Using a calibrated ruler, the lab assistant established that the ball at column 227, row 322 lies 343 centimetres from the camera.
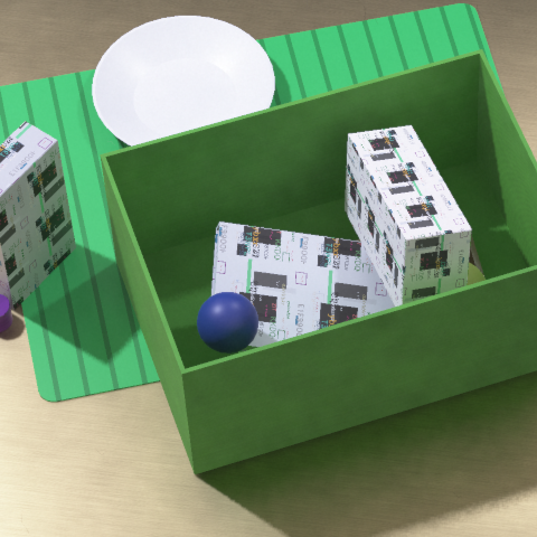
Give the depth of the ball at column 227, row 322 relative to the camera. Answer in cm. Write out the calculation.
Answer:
Distance ~ 343.0 cm (from the question)
No estimate is needed, so the answer is 343.0 cm.
